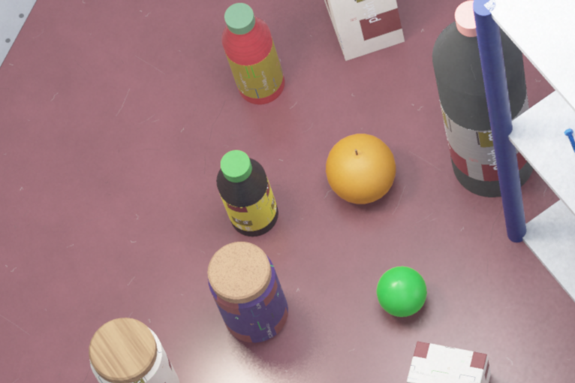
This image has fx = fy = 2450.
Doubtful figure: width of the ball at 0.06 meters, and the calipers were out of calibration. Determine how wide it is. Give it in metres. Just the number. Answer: 0.05
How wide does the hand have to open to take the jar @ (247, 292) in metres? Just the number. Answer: 0.07
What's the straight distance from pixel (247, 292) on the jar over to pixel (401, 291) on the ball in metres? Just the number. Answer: 0.16
